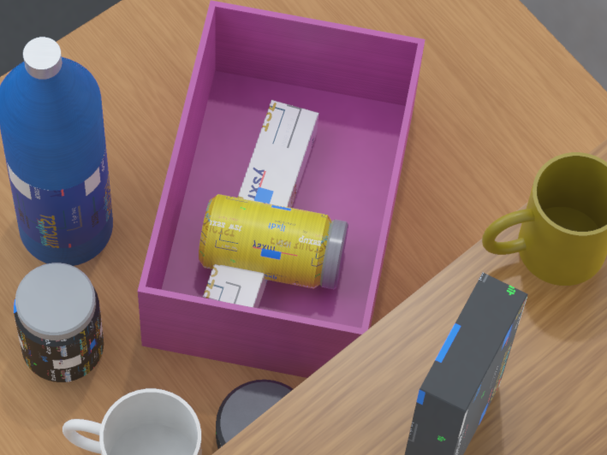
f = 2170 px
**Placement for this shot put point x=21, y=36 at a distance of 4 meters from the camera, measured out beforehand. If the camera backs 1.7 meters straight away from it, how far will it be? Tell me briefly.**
That comes to 5.7 meters.

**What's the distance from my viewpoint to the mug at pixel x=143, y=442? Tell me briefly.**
2.63 meters from the camera.

